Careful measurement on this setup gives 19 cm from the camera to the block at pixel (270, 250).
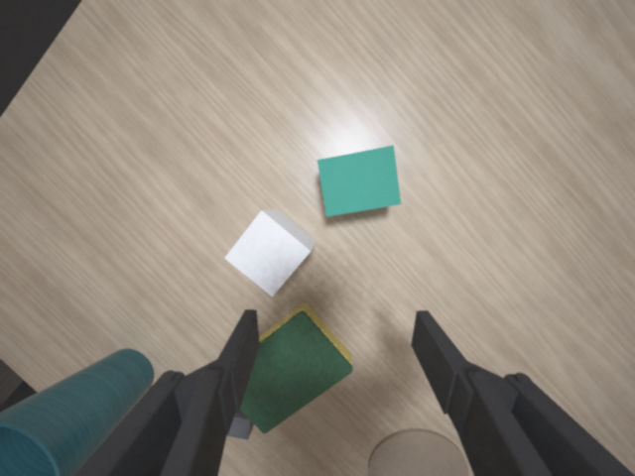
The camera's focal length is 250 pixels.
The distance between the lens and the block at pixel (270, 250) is 19 cm.
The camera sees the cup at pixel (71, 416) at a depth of 19 cm.
